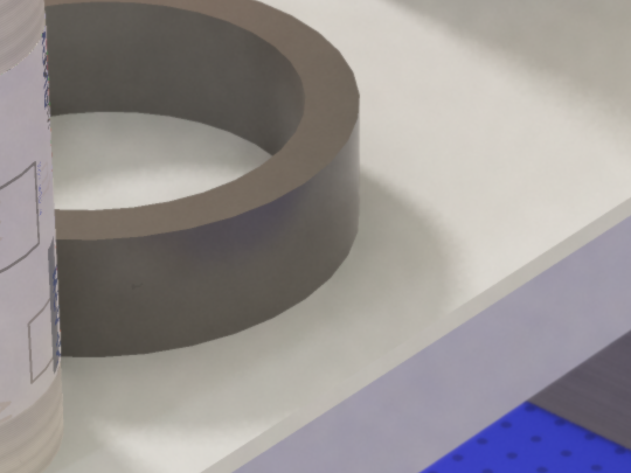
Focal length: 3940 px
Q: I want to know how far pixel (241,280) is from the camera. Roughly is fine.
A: 69 centimetres, roughly.
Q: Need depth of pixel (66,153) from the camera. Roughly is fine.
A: Pixel (66,153) sits about 74 centimetres away.
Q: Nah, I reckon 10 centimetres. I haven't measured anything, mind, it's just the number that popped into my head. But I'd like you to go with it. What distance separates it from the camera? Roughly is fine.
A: Around 74 centimetres.
